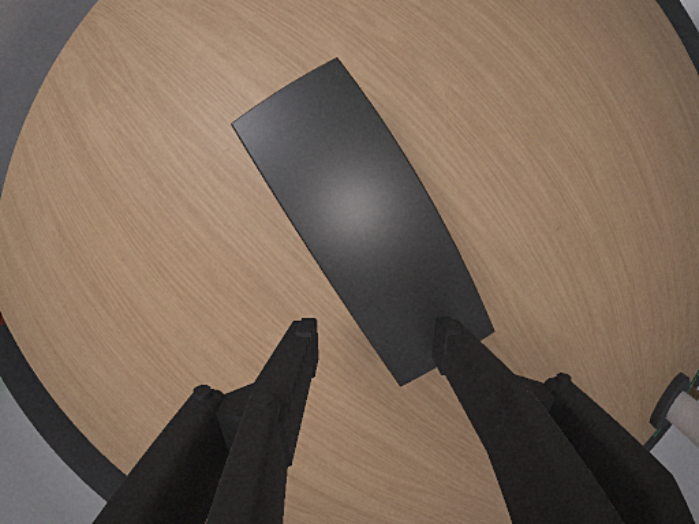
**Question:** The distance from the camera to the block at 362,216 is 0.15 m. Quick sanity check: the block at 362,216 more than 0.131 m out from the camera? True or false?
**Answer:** True

